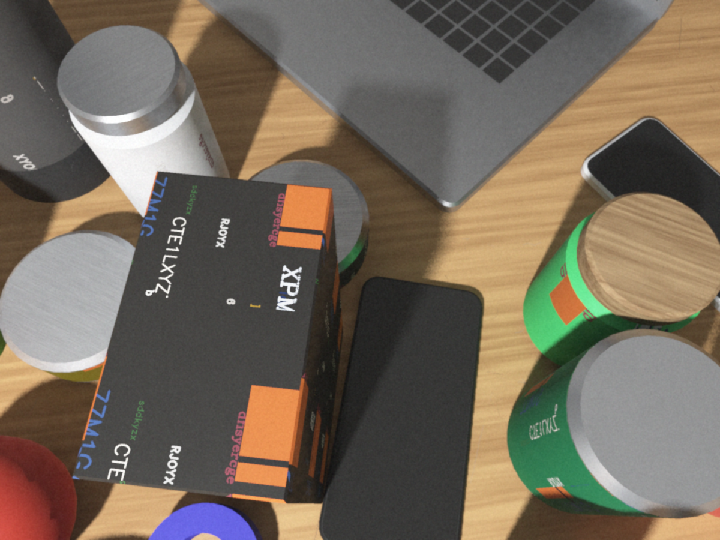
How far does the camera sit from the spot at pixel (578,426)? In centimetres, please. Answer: I'd say 23 centimetres.
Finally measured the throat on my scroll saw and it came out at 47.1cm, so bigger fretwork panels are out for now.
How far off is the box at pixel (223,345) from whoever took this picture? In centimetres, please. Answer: Roughly 17.2 centimetres.
